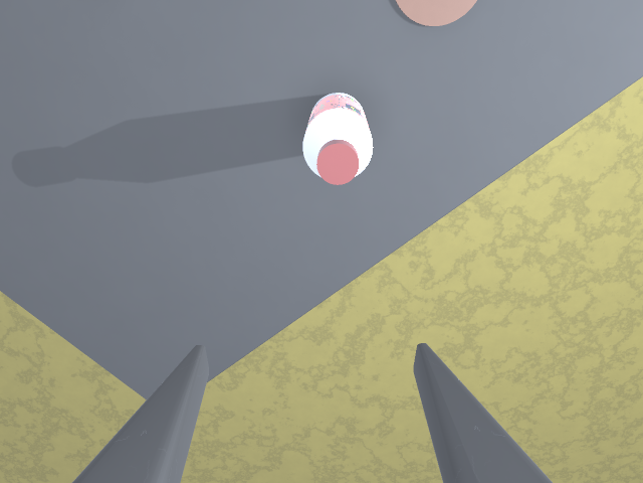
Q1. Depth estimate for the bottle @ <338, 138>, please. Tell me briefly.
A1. Measured from the camera, the bottle @ <338, 138> is 32.1 cm away.

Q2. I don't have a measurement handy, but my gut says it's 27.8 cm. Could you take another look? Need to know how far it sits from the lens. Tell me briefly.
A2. Relative to the camera, the bottle @ <338, 138> sits at a depth of 32.1 cm.

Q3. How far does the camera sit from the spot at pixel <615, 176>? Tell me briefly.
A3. The spot at pixel <615, 176> is at a depth of 134.1 cm.

